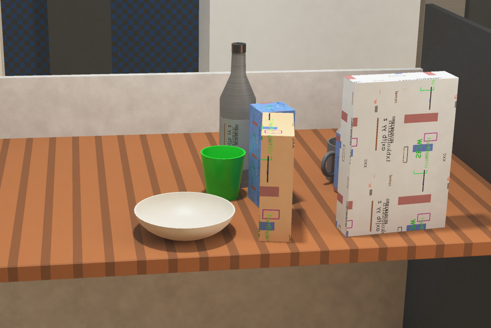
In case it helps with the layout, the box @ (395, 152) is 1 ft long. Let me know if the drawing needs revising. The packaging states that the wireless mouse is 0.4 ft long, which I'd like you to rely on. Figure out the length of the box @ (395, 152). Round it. 1 ft
